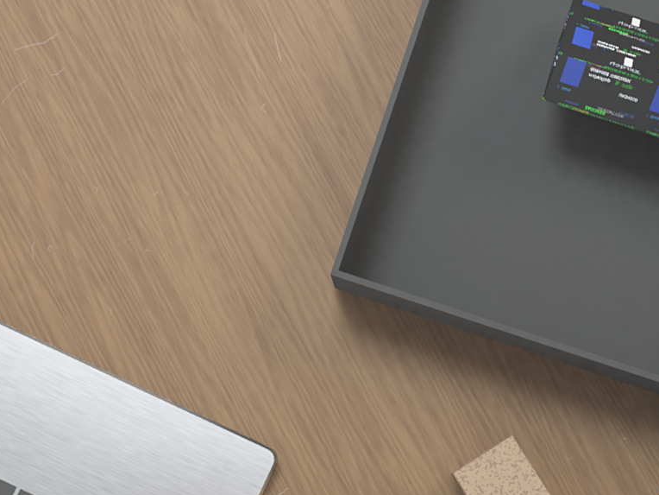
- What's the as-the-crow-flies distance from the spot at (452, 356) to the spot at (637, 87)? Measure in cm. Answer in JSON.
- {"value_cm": 23}
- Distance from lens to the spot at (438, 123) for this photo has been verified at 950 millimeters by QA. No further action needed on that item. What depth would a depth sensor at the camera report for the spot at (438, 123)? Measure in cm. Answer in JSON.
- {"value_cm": 95}
